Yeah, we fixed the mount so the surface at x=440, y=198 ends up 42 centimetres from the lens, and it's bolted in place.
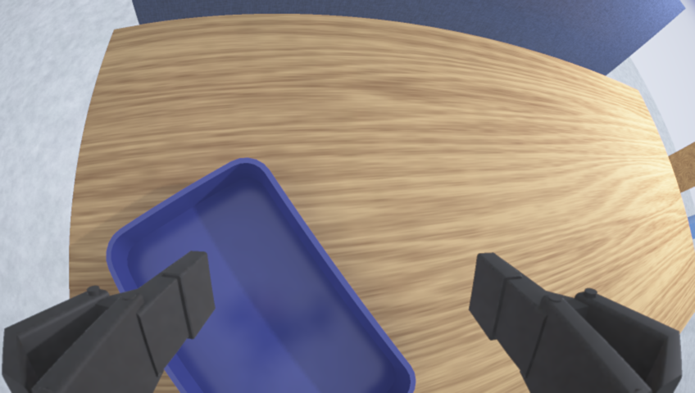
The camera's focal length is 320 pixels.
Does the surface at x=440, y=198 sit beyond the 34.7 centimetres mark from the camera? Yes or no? Yes.
